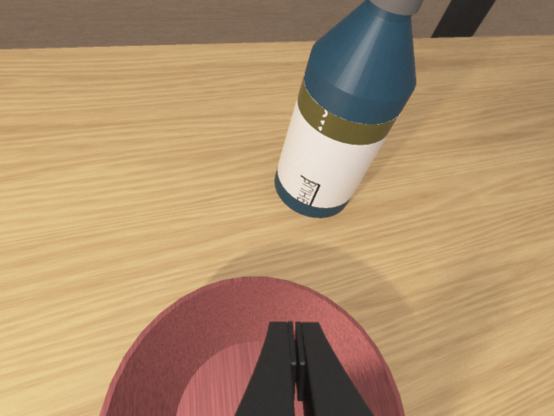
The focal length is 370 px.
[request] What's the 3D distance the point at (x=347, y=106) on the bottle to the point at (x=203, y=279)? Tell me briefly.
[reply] The point at (x=347, y=106) on the bottle and the point at (x=203, y=279) are 14.6 centimeters apart.
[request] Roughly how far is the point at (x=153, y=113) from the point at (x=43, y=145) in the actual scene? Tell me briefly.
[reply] Going straight from the point at (x=153, y=113) to the point at (x=43, y=145) covers 9.2 centimeters.
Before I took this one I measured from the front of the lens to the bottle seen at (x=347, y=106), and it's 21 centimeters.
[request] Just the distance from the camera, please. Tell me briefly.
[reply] The camera sees the bottle seen at (x=347, y=106) at a depth of 21 centimeters.
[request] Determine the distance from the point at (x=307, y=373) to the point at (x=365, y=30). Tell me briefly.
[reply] The distance from the point at (x=307, y=373) to the point at (x=365, y=30) is 17.3 centimeters.
